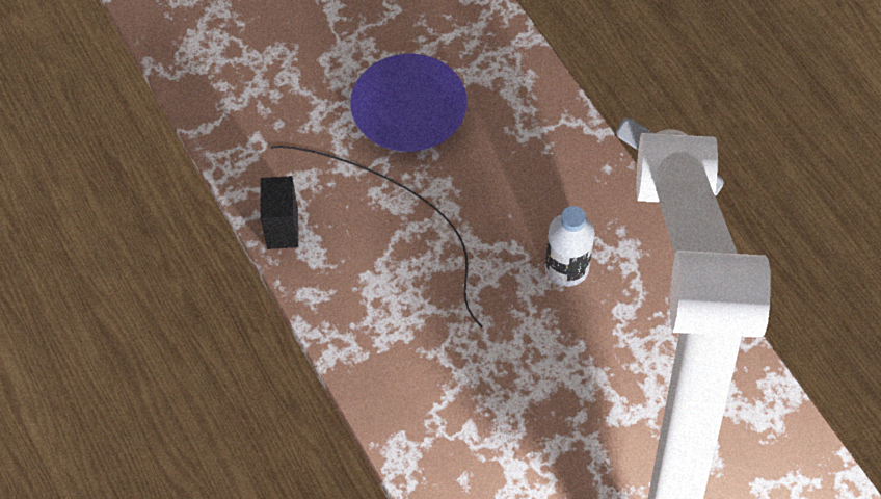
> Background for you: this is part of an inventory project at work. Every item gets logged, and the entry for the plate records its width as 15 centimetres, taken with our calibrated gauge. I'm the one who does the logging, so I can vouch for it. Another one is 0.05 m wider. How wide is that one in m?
0.2 m
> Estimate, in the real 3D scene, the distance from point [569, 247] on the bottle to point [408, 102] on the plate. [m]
About 0.34 m
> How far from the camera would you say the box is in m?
About 1.87 m
